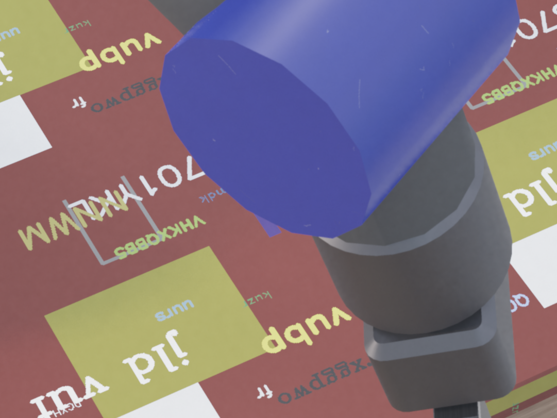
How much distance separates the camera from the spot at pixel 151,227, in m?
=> about 1.522 m
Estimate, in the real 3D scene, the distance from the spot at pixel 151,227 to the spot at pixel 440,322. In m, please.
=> about 0.636 m
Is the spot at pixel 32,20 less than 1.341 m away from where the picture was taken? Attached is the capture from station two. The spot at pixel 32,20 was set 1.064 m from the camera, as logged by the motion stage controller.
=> yep
